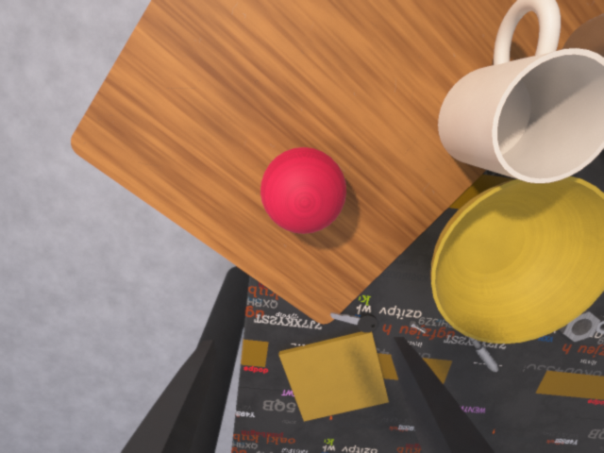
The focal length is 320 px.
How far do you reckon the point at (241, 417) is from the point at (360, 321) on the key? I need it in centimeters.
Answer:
~19.1 cm
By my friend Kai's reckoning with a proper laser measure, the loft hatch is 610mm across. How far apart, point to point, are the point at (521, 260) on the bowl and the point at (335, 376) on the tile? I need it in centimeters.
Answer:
Estimated: 22.5 cm.
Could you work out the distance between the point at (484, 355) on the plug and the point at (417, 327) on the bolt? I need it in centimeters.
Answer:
8.3 cm or so.
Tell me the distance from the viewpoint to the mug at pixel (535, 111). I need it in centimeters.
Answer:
About 25.6 cm from the camera.
